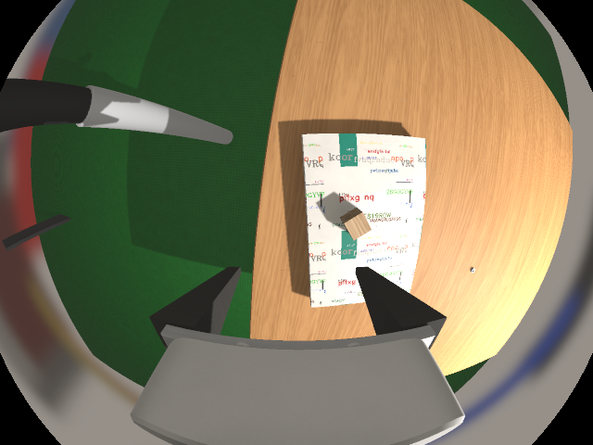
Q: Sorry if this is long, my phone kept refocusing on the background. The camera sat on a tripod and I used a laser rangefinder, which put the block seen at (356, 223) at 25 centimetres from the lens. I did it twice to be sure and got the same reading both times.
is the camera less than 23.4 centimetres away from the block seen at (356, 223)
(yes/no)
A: no
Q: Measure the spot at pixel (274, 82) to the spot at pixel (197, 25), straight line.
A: 94.2 centimetres
